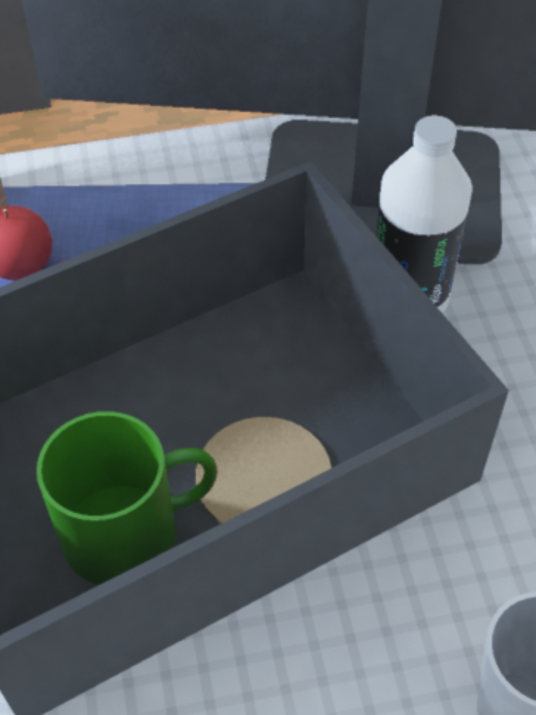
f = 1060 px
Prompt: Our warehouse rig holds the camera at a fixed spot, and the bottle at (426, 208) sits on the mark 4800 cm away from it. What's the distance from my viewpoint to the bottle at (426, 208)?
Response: It looks closer to 80.6 cm, so I'd double-check that 4800 cm.

